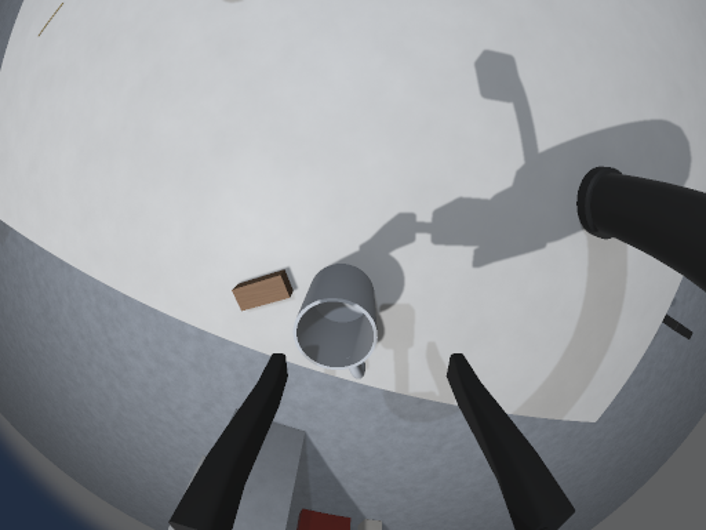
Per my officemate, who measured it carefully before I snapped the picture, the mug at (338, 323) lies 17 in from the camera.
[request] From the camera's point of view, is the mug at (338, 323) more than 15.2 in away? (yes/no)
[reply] Yes
